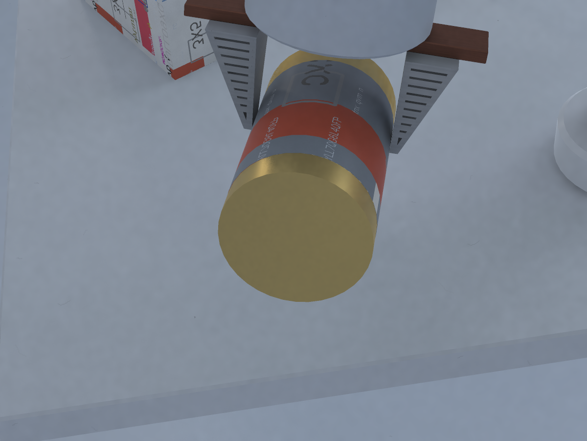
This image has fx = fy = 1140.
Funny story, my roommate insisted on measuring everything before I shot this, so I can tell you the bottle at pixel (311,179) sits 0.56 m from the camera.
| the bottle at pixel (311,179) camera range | 0.56 m |
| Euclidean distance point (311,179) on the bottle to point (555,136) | 0.55 m |
